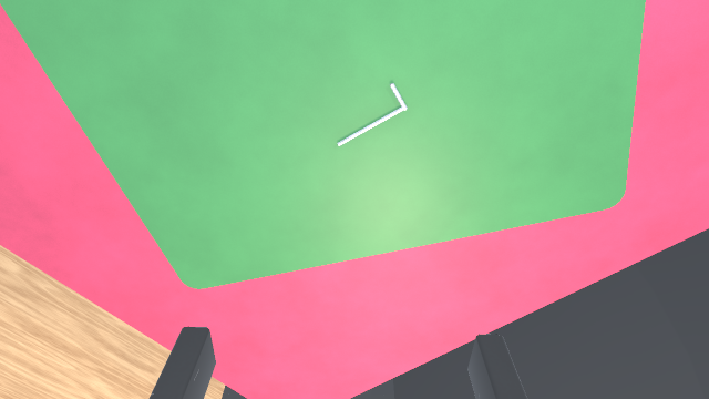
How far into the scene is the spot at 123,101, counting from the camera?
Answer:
286mm.
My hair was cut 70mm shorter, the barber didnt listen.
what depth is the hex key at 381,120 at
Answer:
290mm.
